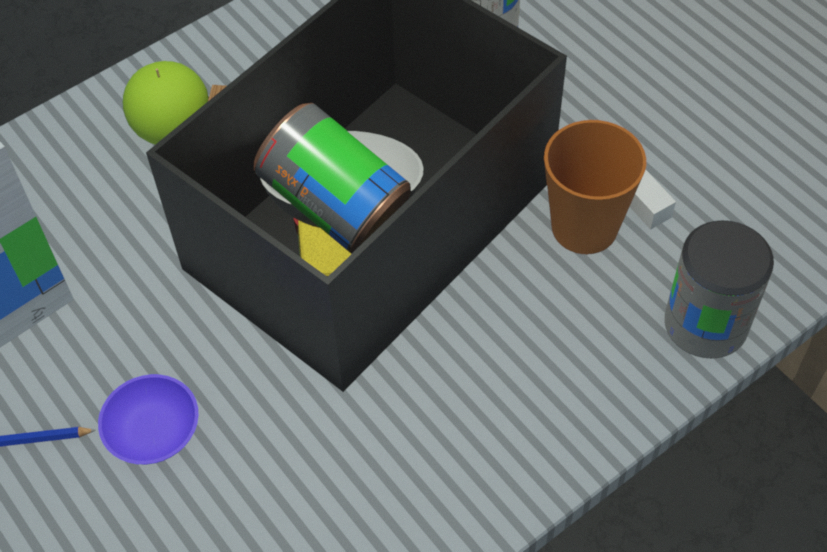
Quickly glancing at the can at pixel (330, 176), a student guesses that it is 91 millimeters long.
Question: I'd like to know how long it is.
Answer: The true length of the can at pixel (330, 176), not its pixel size, is 114 millimeters.

